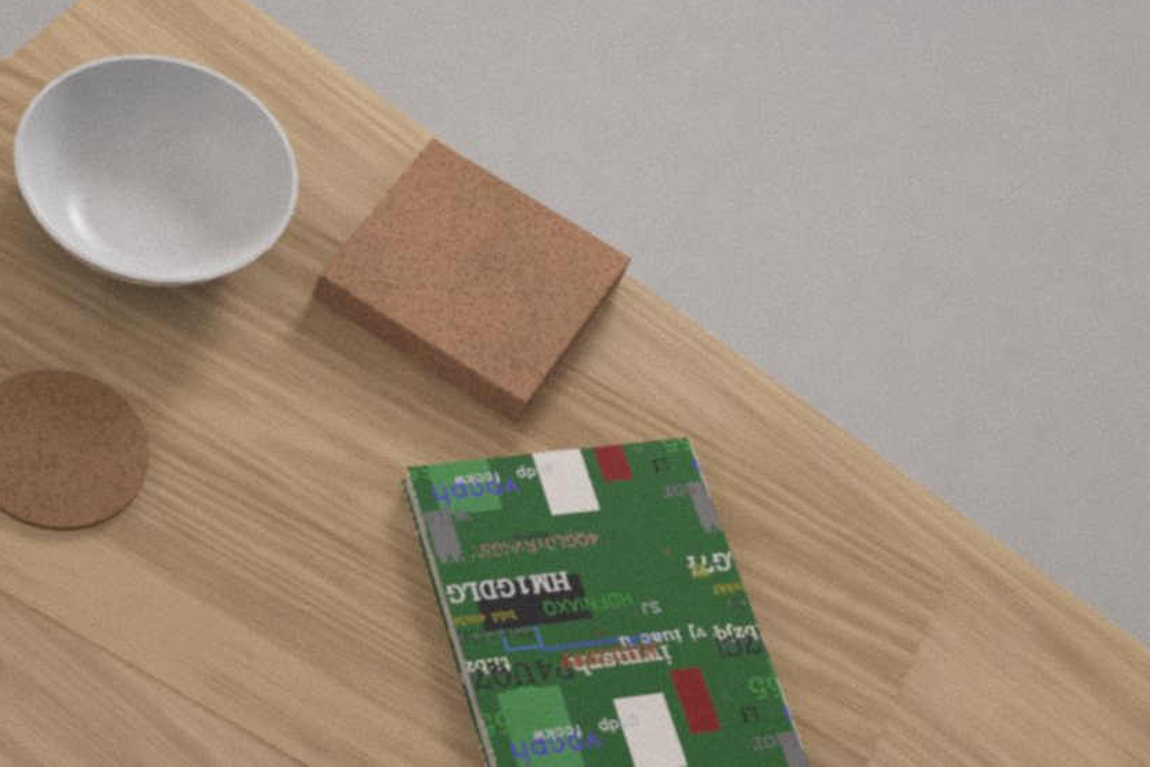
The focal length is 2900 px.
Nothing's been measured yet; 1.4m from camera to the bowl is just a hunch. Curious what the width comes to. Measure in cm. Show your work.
Distance: about 156.6 cm
Opposite edges: (15, 170), (296, 170)
Apparent span = 296 - 15 = 281 px
Physical span = distance * apparent span / focal length = 156.6 * 281 / 2900 = 15.2 cm
